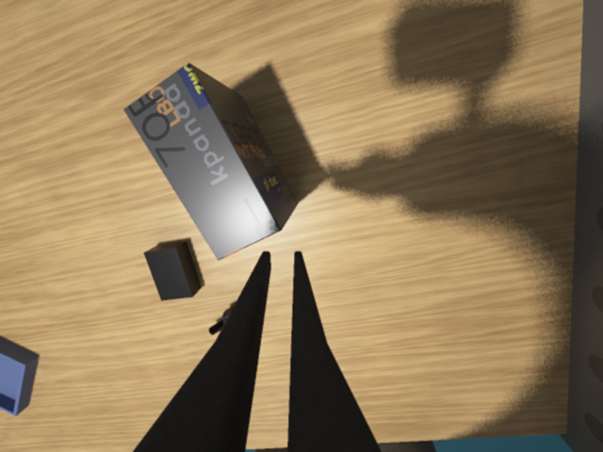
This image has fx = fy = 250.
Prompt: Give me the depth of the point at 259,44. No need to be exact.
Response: 7 in.

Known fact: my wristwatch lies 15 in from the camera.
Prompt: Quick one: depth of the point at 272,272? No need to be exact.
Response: 9 in.

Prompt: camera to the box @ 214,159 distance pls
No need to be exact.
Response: 5 in.

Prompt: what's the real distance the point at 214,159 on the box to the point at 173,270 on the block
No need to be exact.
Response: 5 in.

